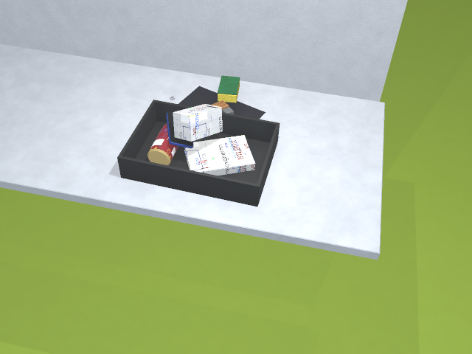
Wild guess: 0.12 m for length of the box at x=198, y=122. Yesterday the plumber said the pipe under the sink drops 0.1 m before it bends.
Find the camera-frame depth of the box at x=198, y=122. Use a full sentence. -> Relative to the camera, the box at x=198, y=122 sits at a depth of 1.36 m.
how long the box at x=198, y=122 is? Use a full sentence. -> The longest visible dimension of the box at x=198, y=122 is 0.14 m.
